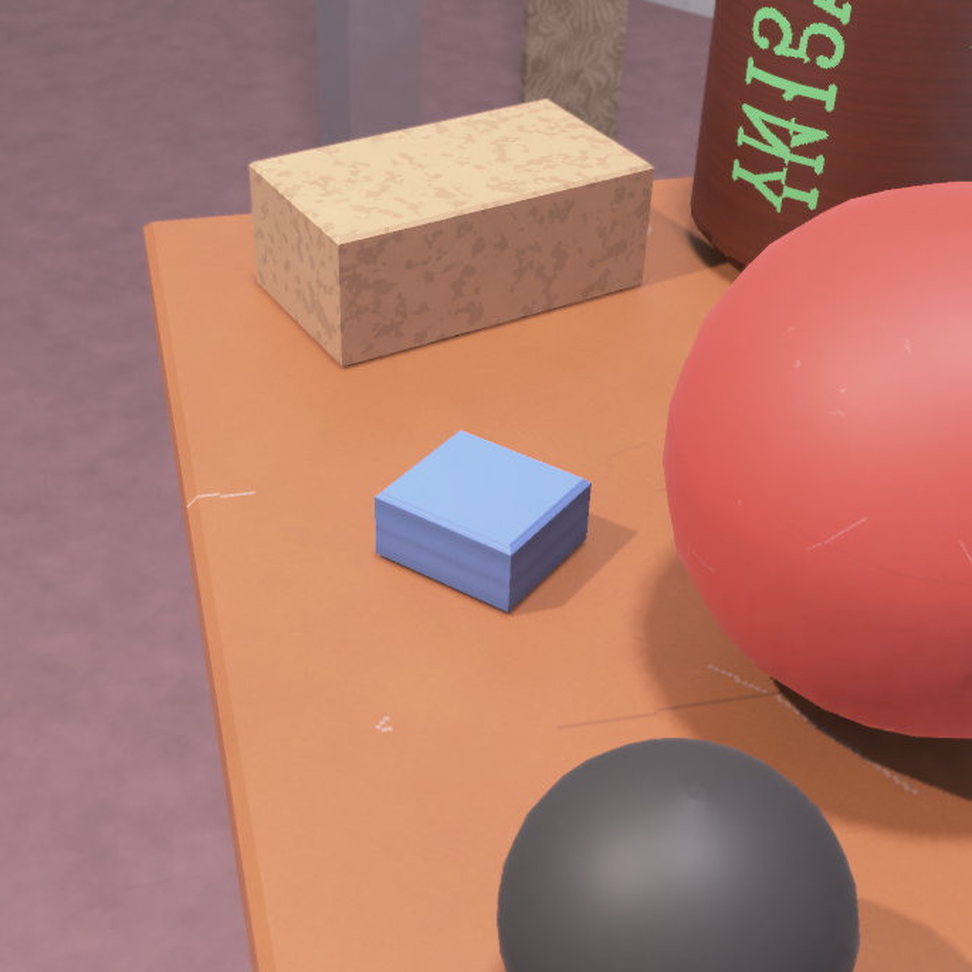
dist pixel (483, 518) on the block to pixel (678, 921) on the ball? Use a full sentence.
Between pixel (483, 518) on the block and pixel (678, 921) on the ball, the distance is 4 inches.
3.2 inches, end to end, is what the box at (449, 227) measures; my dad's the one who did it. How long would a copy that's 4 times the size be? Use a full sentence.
Going by the figure you gave, it's 12.8 inches.
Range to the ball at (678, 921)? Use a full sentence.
The distance between the lens and the ball at (678, 921) is 6.1 inches.
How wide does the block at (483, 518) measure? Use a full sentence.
The span of the block at (483, 518) from edge to edge is 1.2 inches.
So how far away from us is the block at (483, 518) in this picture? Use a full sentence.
The distance between the lens and the block at (483, 518) is 9.6 inches.
